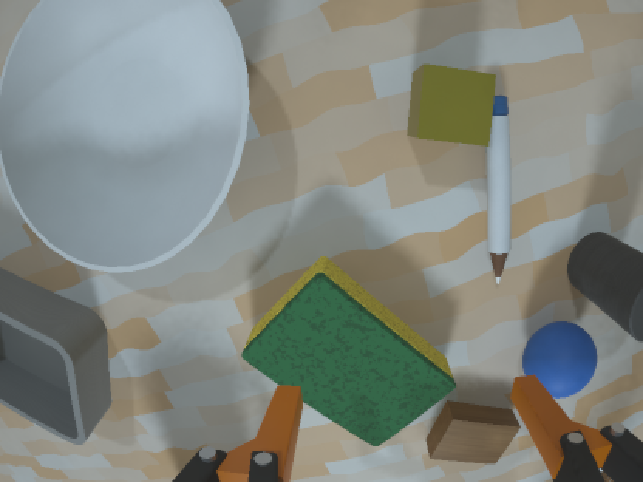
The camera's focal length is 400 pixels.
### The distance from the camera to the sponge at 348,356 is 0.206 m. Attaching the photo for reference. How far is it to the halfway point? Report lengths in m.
0.103 m

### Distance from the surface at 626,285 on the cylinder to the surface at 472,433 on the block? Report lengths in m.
Around 0.144 m

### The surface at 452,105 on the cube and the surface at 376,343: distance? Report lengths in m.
Around 0.125 m

